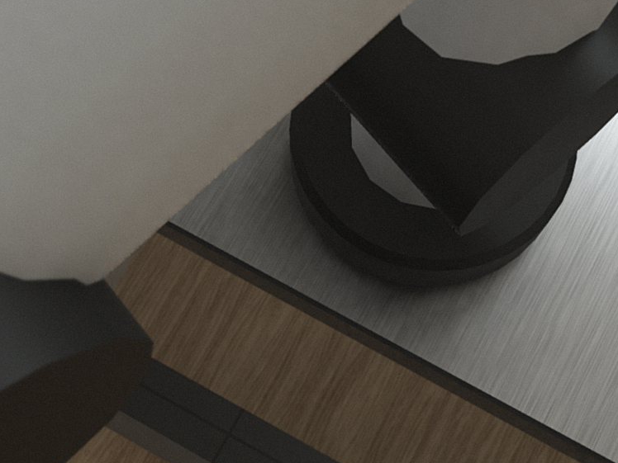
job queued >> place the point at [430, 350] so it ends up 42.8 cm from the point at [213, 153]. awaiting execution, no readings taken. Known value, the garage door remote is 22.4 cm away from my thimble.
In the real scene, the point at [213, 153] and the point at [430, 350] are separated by 28.1 cm, point to point.
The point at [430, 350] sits 46.3 cm from the camera.
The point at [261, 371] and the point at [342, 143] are 71.9 cm apart.
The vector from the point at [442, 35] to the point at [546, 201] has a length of 14.4 cm.
